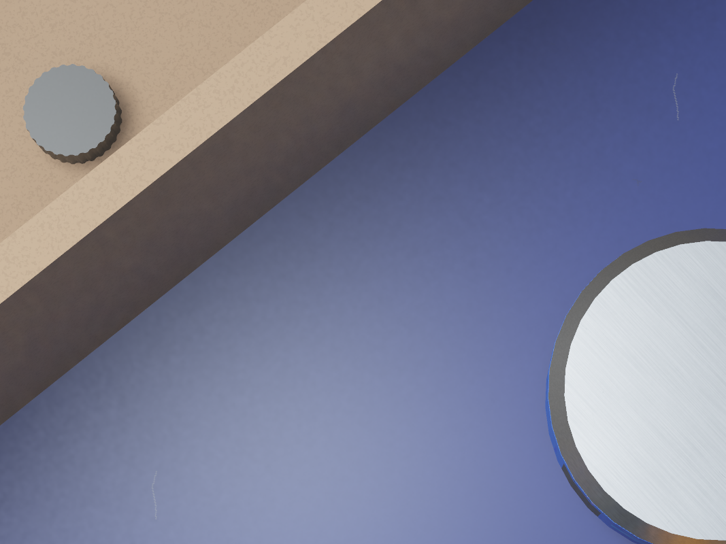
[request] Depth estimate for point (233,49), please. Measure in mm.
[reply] roughly 707 mm
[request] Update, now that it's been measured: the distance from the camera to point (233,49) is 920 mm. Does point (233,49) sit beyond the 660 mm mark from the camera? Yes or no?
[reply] yes
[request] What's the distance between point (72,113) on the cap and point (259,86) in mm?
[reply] roughly 159 mm
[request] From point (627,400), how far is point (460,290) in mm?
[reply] roughly 84 mm
